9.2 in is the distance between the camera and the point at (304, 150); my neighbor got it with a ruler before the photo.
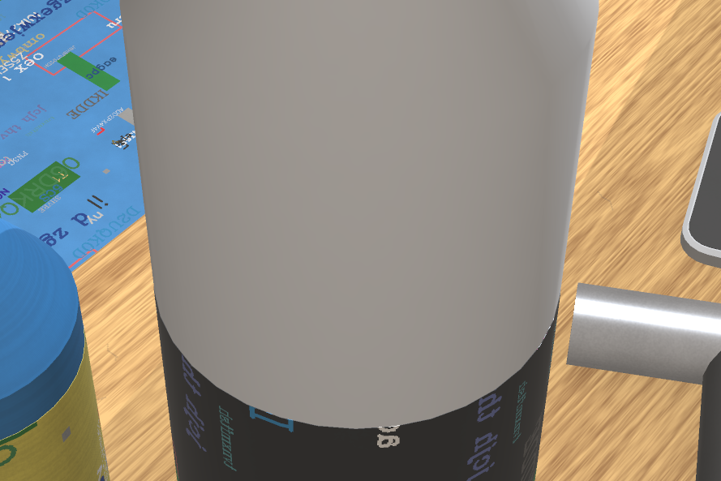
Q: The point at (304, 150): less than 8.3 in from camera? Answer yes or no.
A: no
